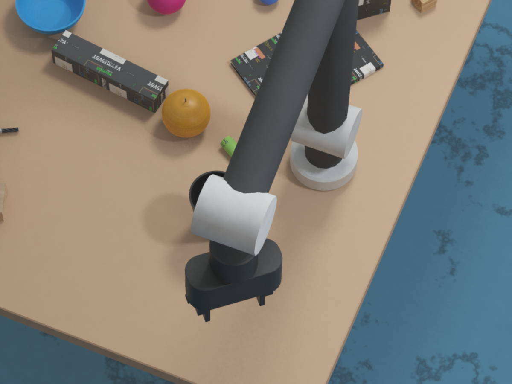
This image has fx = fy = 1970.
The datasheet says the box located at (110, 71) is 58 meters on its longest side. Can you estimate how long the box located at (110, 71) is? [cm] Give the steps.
58 meters can't be right, so I'll go by the picture.
Depth ≈ 311.5 cm
Edges: (55, 44), (165, 98)
Apparent span = √((165 − 55)² + (98 − 44)²) = 123 px
Real span = depth × apparent span / focal length = 311.5 × 123 / 1970 = 19.4 cm
